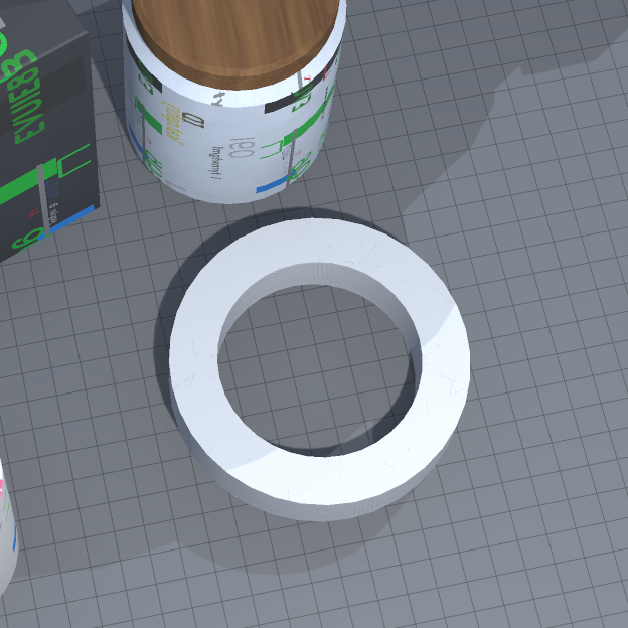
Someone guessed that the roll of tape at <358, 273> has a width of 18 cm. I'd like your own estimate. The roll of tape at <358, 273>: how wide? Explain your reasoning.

Depth ~ 83.4 cm
Edge pixels: (169, 369), (469, 369)
Span in the image = 469 - 169 = 300 px
Focal length ~ 2260 px
Actual span = depth * span in the image / focal length = 83.4 * 300 / 2260 = 11.1 cm
